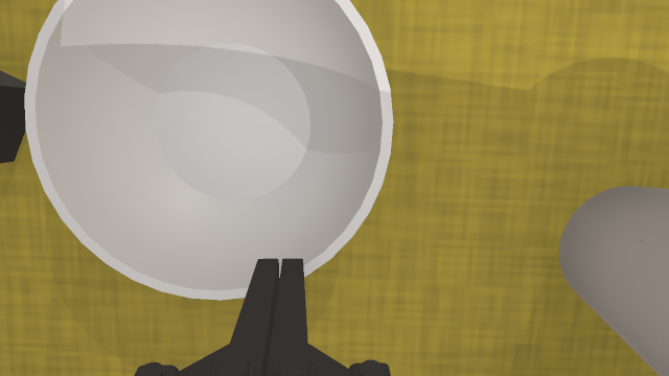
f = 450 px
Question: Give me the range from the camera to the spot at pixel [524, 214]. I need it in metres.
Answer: 0.16

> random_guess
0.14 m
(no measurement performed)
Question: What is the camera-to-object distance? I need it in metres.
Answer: 0.16

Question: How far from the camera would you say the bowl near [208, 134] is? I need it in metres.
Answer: 0.15

